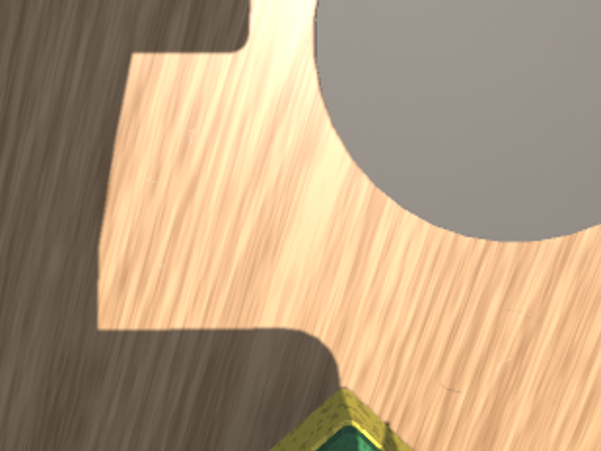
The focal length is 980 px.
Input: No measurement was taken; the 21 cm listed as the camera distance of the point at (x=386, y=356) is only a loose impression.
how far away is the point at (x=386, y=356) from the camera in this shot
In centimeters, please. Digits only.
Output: 26.1
